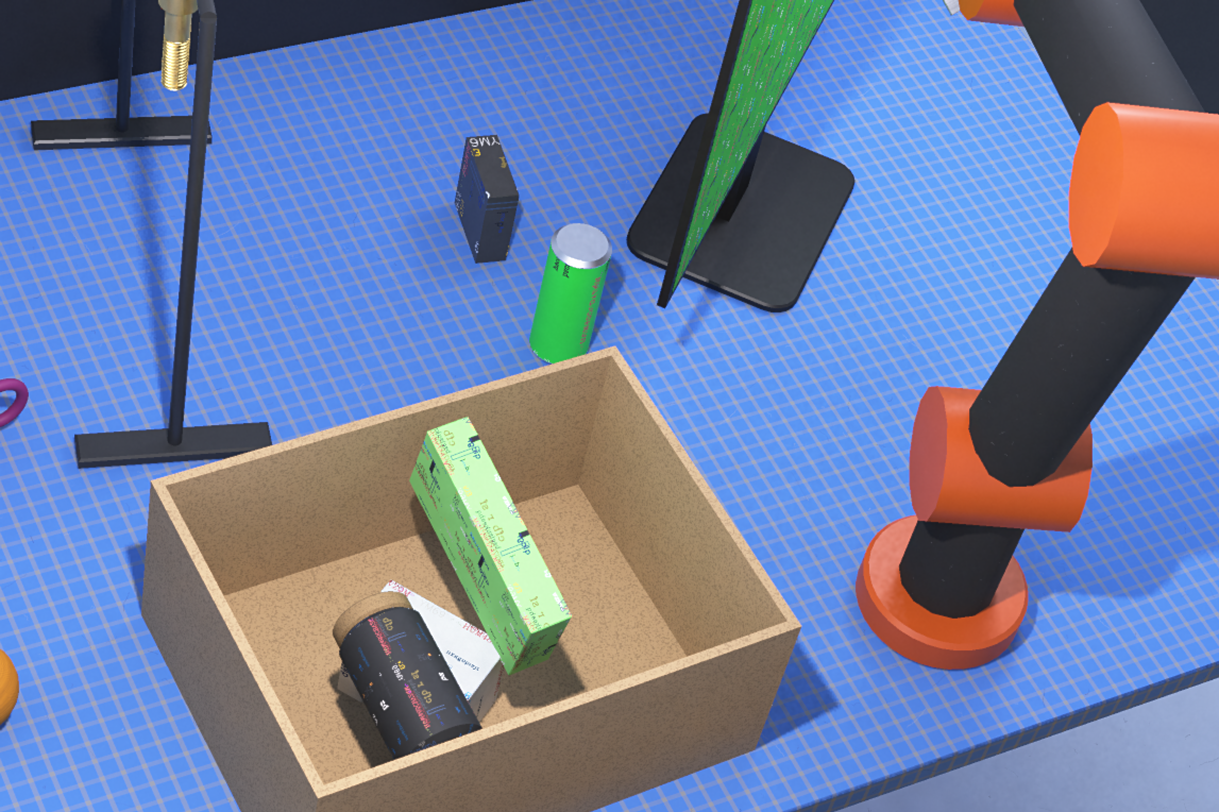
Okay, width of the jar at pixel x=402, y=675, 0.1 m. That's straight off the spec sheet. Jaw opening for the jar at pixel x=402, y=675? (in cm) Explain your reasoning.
Real span: about 10.0 cm (as stated)
Answer: 10.0 cm
